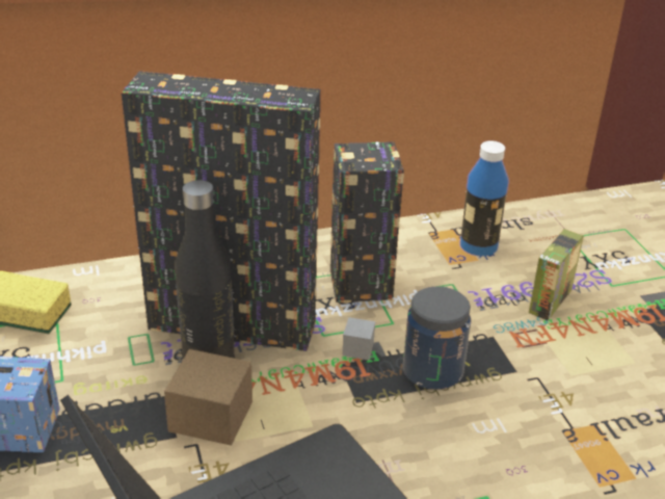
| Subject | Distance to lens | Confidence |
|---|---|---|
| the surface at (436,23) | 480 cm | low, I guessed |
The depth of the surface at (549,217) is 134.9 cm.
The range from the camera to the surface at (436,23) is 416.8 cm.
